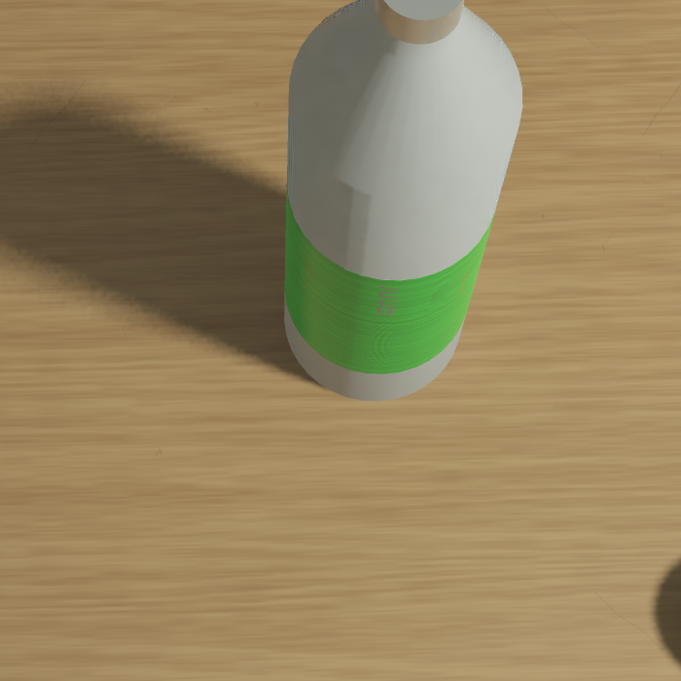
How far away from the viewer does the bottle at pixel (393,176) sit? Approx. 64.4 centimetres
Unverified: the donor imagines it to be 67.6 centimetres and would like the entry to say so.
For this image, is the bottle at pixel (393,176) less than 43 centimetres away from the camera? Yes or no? No
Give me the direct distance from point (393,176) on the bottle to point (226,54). Approx. 31.3 centimetres
